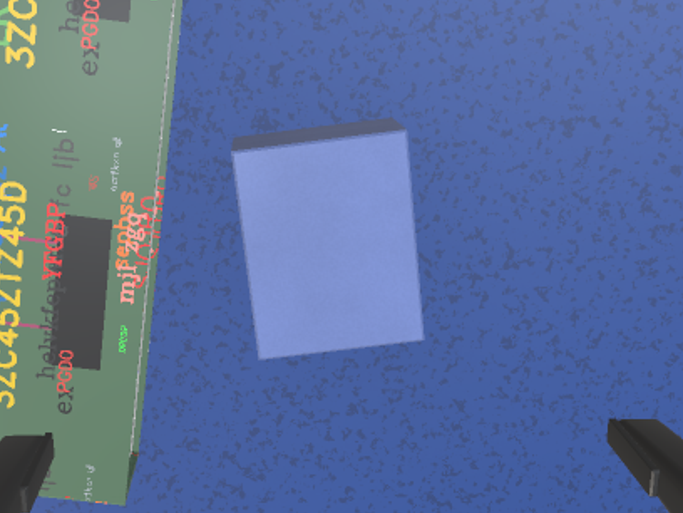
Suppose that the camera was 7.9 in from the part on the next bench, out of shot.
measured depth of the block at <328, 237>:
9.7 in
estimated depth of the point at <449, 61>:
10.5 in
